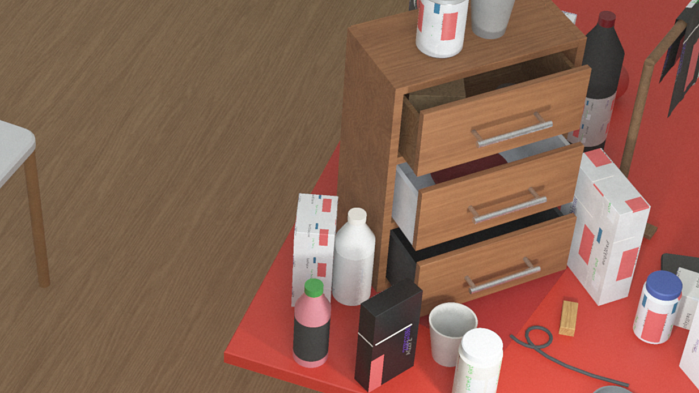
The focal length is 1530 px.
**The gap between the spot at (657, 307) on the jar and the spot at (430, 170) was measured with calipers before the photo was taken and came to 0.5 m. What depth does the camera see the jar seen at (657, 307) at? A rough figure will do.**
approximately 2.8 m

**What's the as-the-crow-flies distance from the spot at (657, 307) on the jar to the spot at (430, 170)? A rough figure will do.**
0.5 m

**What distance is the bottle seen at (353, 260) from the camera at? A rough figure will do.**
approximately 2.8 m

